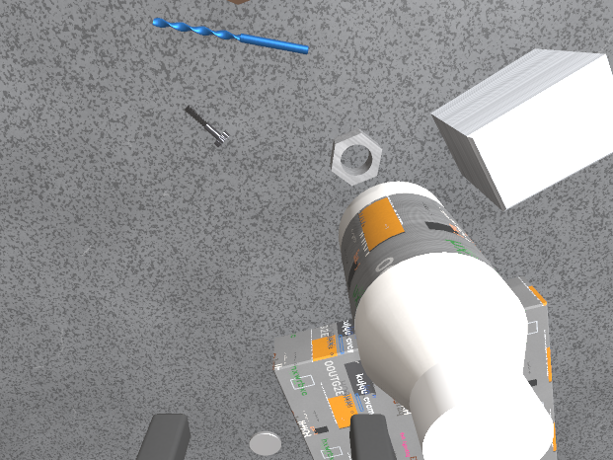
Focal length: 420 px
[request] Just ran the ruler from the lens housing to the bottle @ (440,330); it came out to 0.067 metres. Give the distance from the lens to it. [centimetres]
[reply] 6.7 cm
